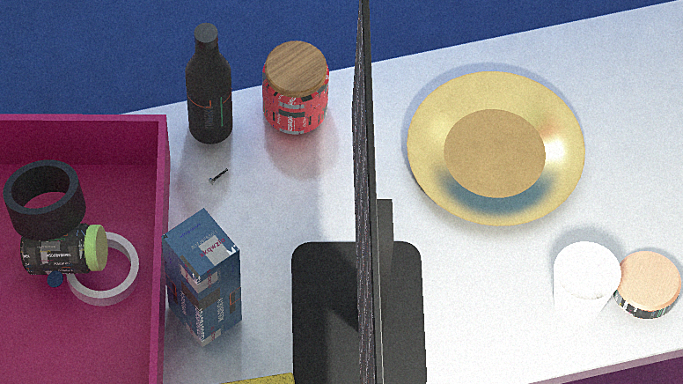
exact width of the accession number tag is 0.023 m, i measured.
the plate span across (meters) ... 0.24
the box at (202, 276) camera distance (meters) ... 2.4
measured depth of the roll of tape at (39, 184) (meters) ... 2.59
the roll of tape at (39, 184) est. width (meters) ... 0.09
